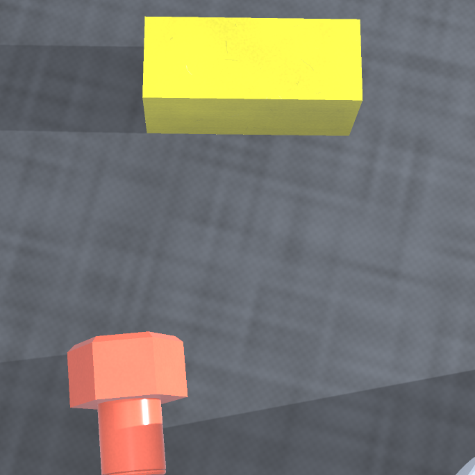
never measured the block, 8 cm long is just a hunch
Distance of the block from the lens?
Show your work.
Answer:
Real span ~ 6.9 cm
Endpoints: (143, 74), (361, 77)
Span in the image = sqrt((361 - 143)**2 + (77 - 74)**2) = 218 px
Focal length ~ 1220 px
Distance = focal length * real span / span in the image = 1220 * 6.9 / 218 = 38.6 cm
